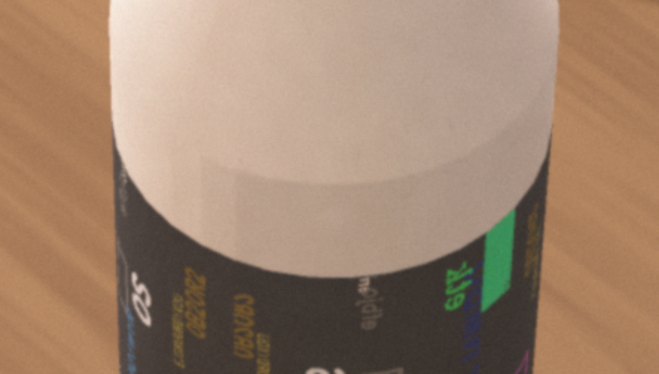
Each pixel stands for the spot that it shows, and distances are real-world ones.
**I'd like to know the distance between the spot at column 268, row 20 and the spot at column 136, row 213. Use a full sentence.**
The vector from the spot at column 268, row 20 to the spot at column 136, row 213 has a length of 5.5 cm.

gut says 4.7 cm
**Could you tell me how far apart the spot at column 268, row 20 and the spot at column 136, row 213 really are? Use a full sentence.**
A straight line from the spot at column 268, row 20 to the spot at column 136, row 213 would be 5.5 cm long.

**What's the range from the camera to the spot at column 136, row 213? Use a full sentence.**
Seen from the camera, the spot at column 136, row 213 lies at a depth of 71 cm.

